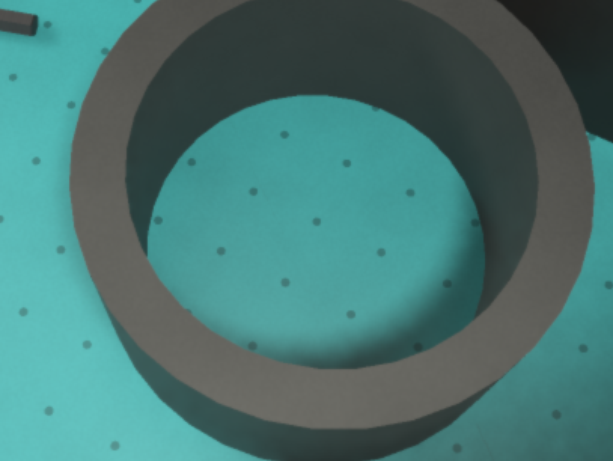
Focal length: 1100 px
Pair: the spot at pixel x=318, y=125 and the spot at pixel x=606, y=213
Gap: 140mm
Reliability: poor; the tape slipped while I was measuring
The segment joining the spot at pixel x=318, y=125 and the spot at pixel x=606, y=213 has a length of 69mm.
